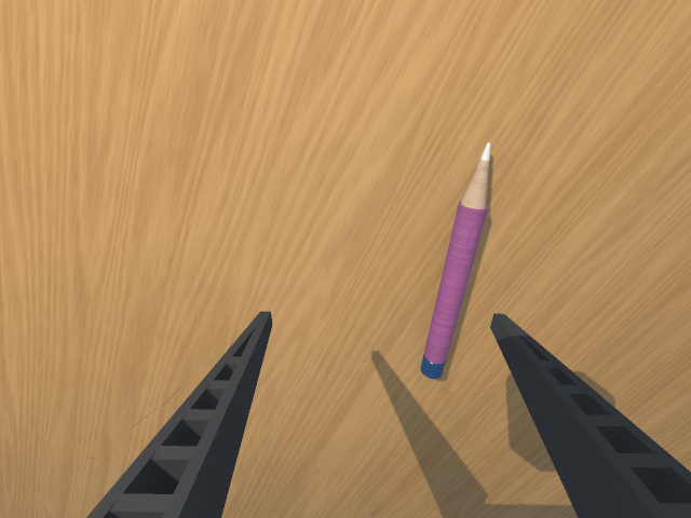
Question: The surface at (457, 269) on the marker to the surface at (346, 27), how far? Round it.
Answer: Approximately 11 cm.

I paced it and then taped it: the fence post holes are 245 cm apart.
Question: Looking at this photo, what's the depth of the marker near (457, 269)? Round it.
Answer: It's about 15 cm away.

